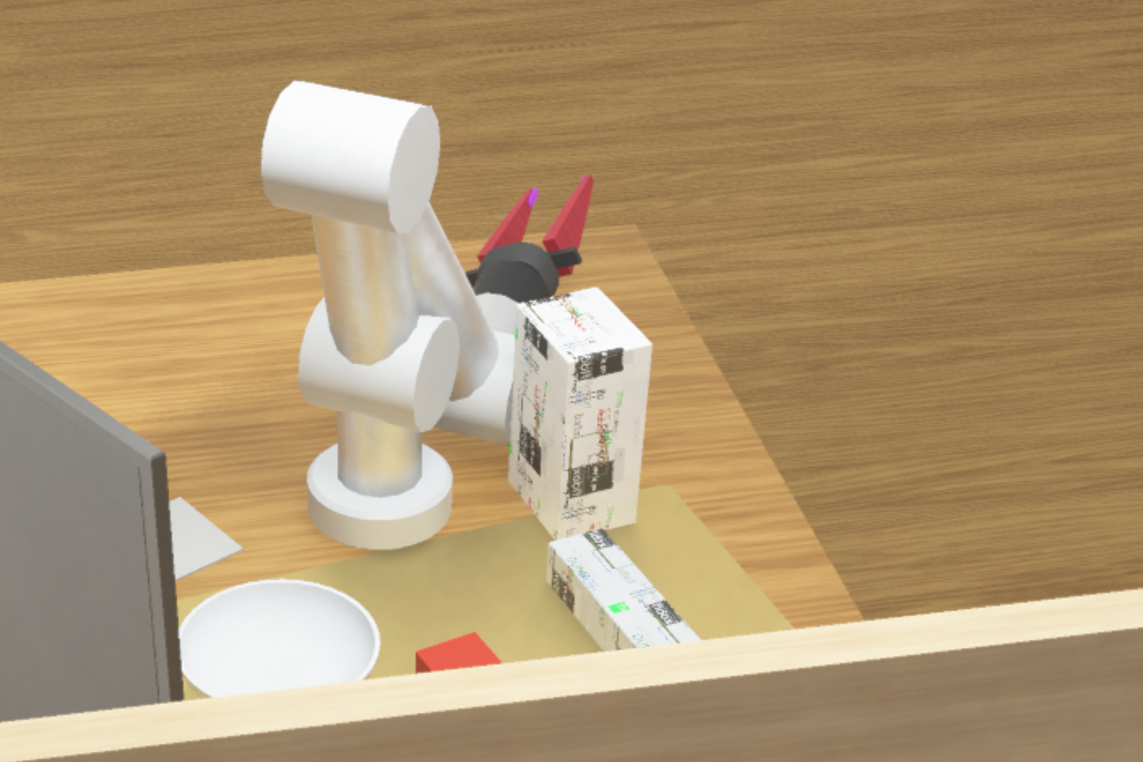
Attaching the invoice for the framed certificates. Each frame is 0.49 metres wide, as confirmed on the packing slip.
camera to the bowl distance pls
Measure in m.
Approximately 1.47 metres.
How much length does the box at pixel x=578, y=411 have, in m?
Approximately 0.18 metres.
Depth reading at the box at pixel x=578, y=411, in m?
Approximately 1.5 metres.
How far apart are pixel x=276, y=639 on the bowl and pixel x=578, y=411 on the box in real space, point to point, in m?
Approximately 0.27 metres.
